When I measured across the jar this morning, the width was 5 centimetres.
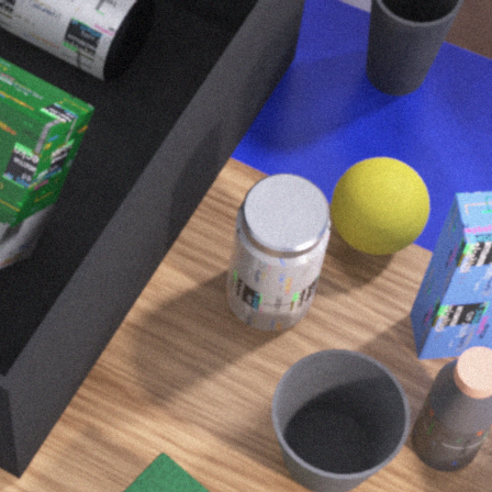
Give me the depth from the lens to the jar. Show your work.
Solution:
Real size ≈ 5.0 cm, as given
Edge pixels: (233, 240), (321, 263)
Size in pixels = √((321 - 233)² + (263 - 240)²) = 91 px
Focal length ≈ 1790 px
Depth = focal length × real size / size in pixels = 1790 × 5.0 / 91 = 98.4 cm
